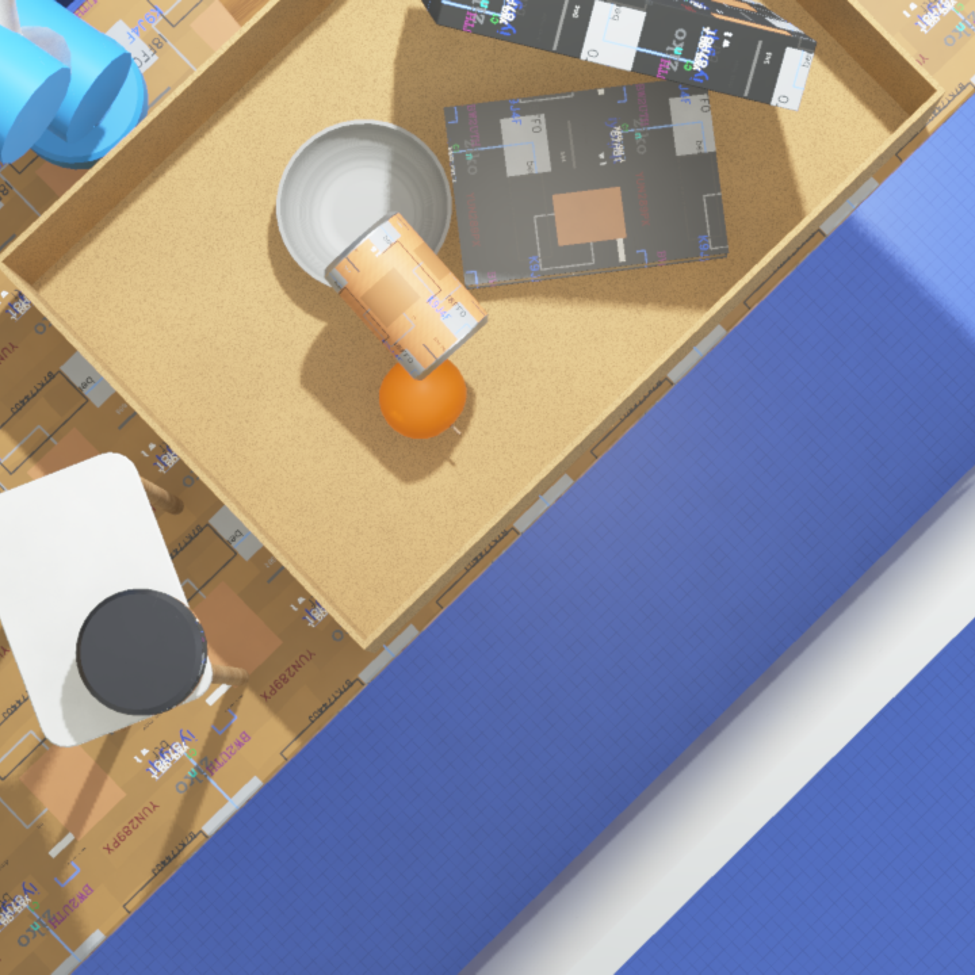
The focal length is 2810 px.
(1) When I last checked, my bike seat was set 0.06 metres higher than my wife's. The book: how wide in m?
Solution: Roughly 0.14 metres
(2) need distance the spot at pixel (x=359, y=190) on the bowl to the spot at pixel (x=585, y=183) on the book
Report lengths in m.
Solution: Roughly 0.18 metres
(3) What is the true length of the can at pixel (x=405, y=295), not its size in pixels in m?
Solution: Roughly 0.11 metres
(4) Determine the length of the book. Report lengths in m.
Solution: Roughly 0.2 metres
